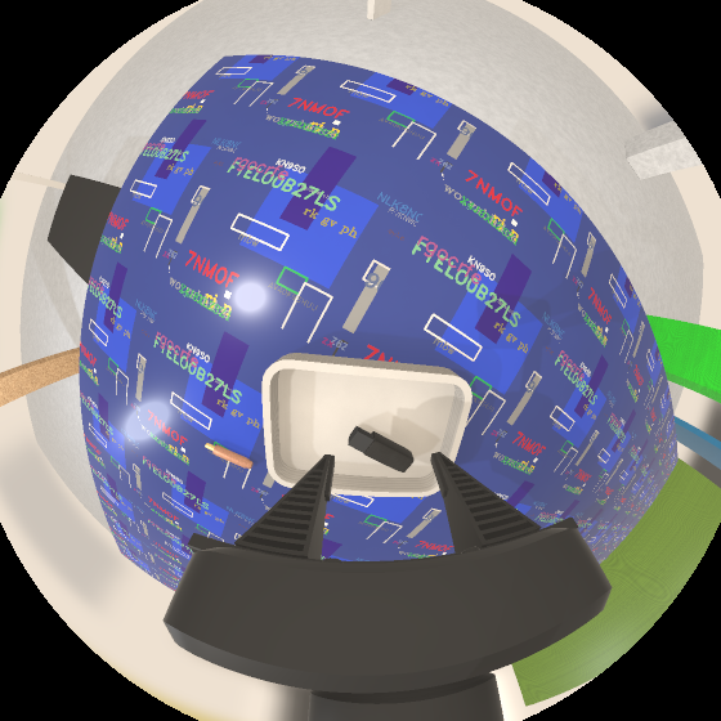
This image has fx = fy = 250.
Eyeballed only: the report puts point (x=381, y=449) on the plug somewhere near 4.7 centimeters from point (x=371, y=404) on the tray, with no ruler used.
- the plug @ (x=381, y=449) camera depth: 18 centimeters
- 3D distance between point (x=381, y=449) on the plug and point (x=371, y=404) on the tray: 3.6 centimeters
